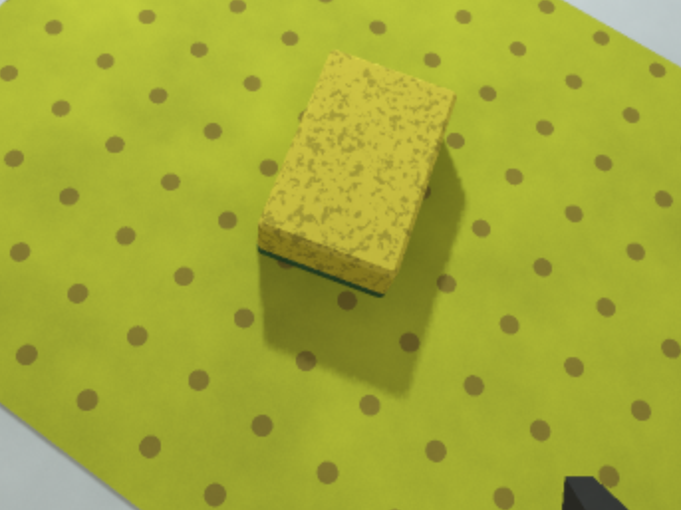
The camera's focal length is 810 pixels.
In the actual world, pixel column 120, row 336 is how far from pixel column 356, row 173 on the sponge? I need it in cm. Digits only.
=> 11.6
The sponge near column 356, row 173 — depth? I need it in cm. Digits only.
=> 32.4
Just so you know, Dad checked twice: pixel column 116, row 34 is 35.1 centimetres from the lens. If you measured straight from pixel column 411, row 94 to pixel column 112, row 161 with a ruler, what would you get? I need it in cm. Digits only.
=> 12.7
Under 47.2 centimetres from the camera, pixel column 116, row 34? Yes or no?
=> Yes.
